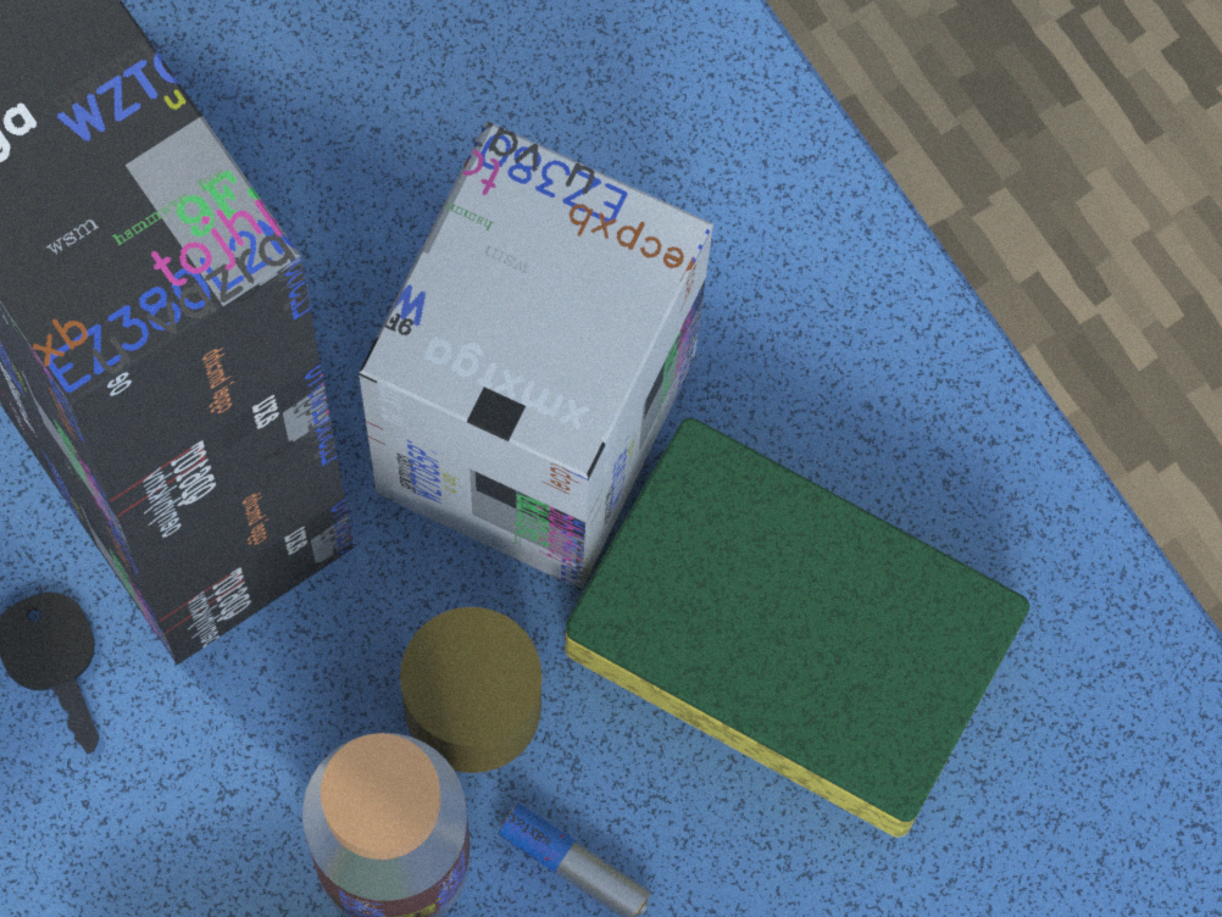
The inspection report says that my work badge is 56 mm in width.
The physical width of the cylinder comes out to 37 mm.
